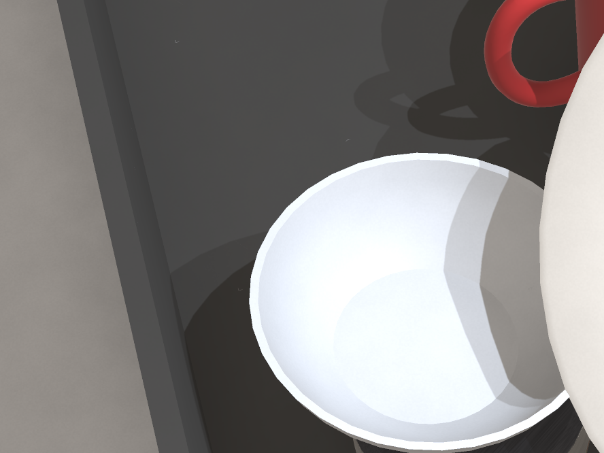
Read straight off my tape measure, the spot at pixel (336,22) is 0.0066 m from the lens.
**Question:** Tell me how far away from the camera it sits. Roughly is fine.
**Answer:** That 0.0066 m doesn't fit this picture. I'd estimate 1.04 m.

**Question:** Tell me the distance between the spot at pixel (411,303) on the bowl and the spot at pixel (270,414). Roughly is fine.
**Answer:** Roughly 0.07 m in a straight line.

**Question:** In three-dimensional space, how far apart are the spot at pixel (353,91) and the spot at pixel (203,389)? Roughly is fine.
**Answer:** ~0.14 m

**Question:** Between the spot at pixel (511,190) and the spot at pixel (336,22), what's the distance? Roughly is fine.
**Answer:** ~0.15 m

